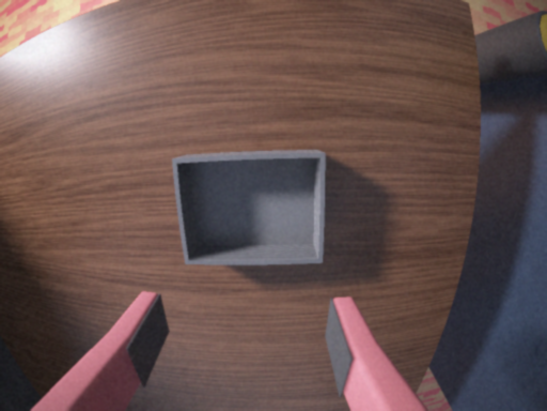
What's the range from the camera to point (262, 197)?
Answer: The camera is 24cm from point (262, 197).
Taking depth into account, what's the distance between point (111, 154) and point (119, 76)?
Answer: Close to 7.8cm.
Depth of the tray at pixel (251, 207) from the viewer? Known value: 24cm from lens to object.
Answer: 24cm from the camera.
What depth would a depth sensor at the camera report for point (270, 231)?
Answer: 24.6cm.
